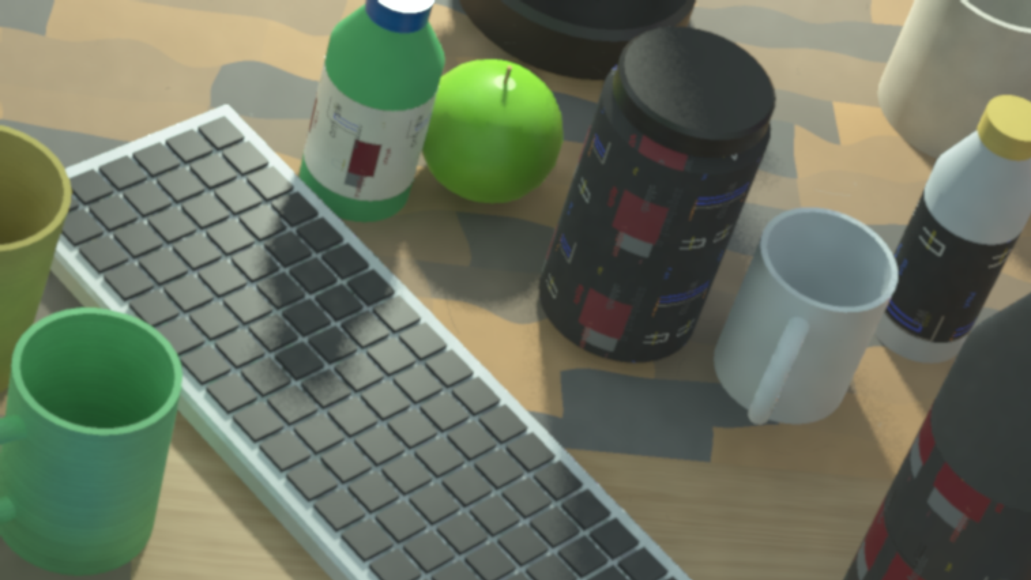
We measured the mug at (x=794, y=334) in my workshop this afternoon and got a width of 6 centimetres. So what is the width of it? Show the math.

Real size ≈ 6.0 cm, as given
Answer: 6.0 cm
